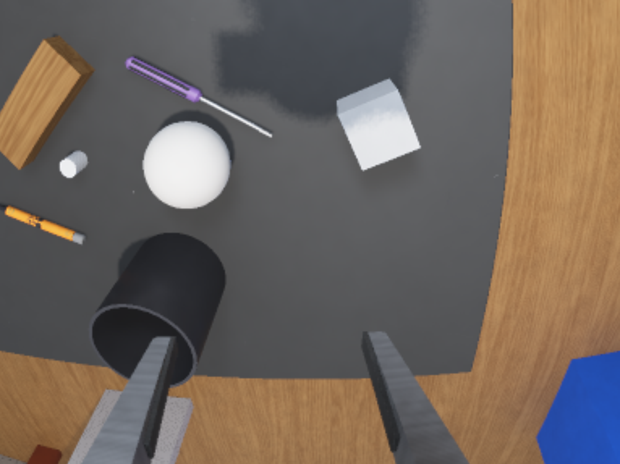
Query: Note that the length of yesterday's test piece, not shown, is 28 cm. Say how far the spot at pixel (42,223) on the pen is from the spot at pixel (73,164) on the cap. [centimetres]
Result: 9.4
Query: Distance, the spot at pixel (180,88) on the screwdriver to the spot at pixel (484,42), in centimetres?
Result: 23.7
